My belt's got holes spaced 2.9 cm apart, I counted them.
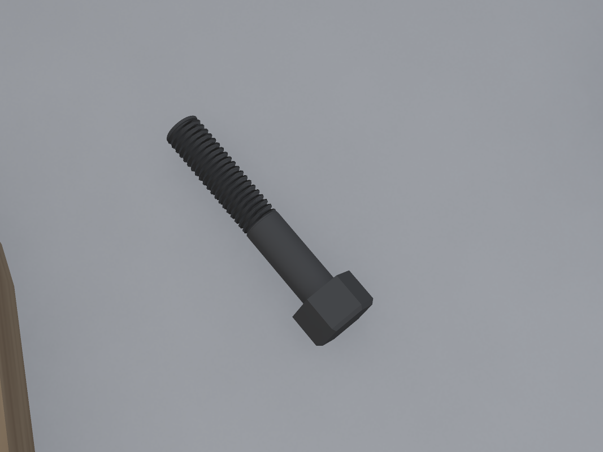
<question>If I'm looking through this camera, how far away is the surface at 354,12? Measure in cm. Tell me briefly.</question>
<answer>Somewhere near 25 cm.</answer>
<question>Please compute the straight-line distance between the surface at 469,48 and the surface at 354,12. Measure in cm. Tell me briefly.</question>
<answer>Around 3.3 cm.</answer>
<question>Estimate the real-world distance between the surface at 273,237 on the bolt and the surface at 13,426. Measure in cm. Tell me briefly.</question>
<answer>~7.3 cm</answer>
